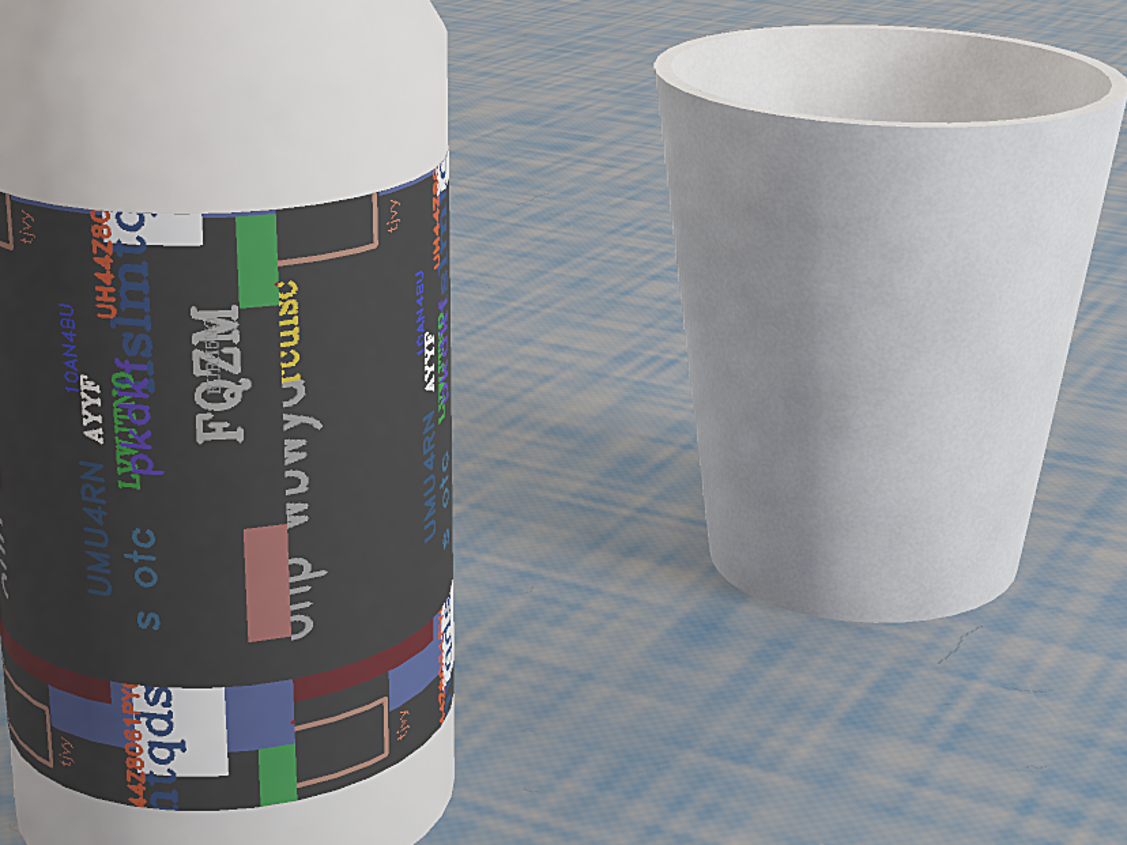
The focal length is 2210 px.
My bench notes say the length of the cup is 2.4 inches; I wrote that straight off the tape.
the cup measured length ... 2.4 inches
